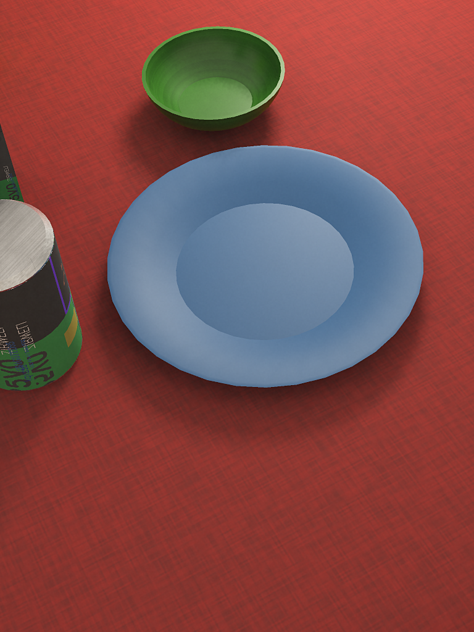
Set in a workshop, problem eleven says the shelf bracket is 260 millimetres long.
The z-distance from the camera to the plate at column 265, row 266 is 708 millimetres.
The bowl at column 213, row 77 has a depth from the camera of 833 millimetres.
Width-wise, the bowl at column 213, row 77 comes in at 111 millimetres.
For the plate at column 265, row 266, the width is 216 millimetres.
